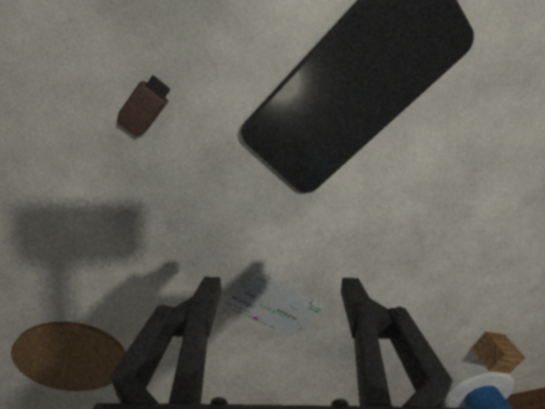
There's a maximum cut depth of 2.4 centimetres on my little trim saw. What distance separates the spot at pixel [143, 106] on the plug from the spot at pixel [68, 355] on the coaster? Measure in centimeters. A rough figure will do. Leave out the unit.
27
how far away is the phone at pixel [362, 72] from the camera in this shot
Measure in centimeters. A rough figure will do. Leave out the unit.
18
